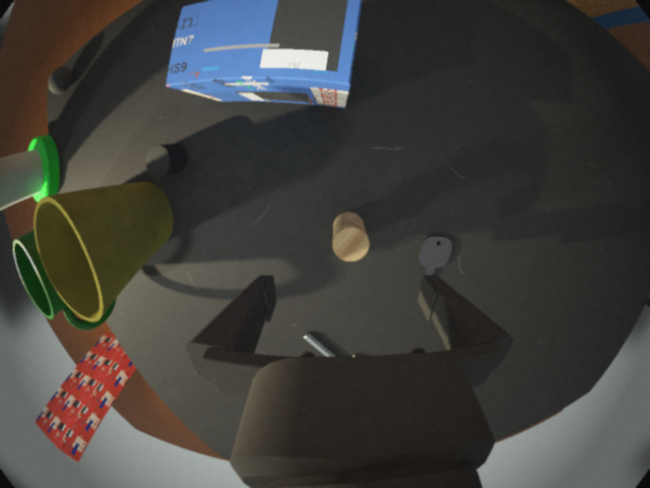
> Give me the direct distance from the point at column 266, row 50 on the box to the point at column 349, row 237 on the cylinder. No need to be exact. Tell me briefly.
Estimated: 4 inches.
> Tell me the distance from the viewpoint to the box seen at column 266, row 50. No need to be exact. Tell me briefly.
About 3 inches from the camera.
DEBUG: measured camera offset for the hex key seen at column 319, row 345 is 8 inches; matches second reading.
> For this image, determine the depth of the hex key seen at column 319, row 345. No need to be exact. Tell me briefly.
From what you told me, 8 inches.
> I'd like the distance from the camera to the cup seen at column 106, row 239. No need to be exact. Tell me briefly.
4 inches.
